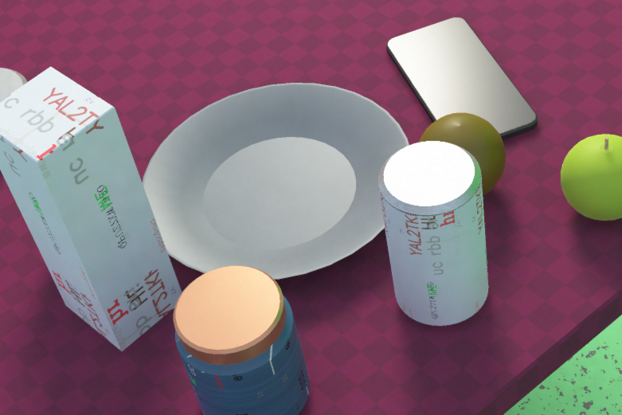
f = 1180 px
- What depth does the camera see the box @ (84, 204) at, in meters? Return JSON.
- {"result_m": 0.749}
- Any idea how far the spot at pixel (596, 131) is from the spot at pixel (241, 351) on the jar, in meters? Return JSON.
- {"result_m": 0.373}
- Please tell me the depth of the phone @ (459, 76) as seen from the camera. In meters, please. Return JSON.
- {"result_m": 0.98}
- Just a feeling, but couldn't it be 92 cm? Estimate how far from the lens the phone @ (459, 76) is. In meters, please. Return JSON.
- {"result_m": 0.98}
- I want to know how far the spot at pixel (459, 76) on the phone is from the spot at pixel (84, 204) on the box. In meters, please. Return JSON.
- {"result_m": 0.369}
